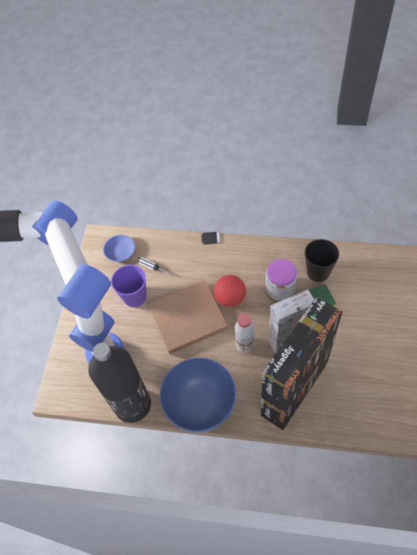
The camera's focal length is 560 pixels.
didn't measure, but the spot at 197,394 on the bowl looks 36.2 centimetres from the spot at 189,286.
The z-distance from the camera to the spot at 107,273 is 148.8 centimetres.
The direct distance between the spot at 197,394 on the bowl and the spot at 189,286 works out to 28 centimetres.
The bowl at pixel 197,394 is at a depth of 129.7 centimetres.
